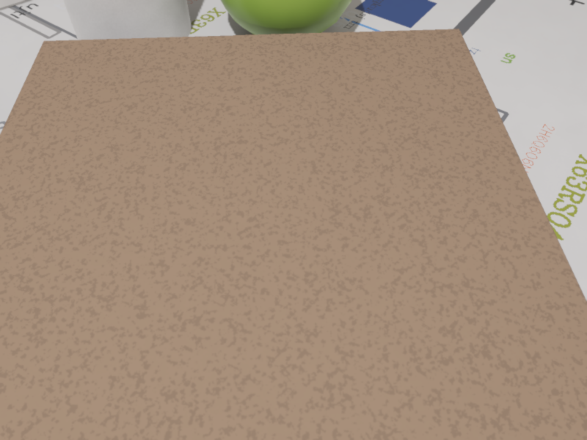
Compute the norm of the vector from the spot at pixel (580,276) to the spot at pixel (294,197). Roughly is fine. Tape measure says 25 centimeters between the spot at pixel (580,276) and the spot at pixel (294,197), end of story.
25 centimeters.

